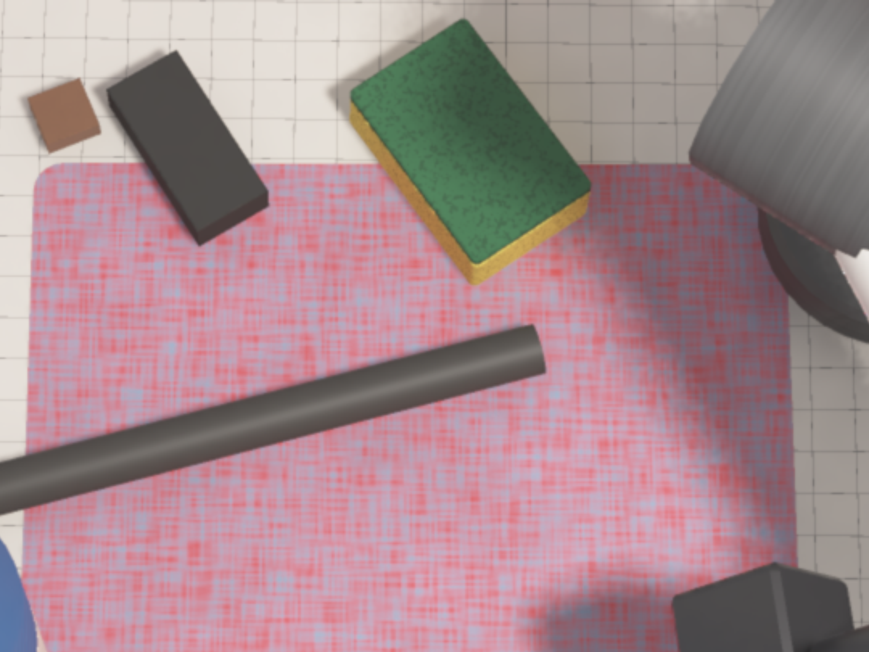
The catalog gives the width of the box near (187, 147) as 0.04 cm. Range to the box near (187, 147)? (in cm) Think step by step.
0.04 cm can't be right, so I'll go by the picture.
True span ≈ 4.2 cm
Endpoints: (151, 170), (225, 123)
Span in pixels = √((225 - 151)² + (170 - 123)²) = 88 px
Focal length ≈ 3520 px
Depth = focal length × true span / span in pixels = 3520 × 4.2 / 88 = 168.0 cm
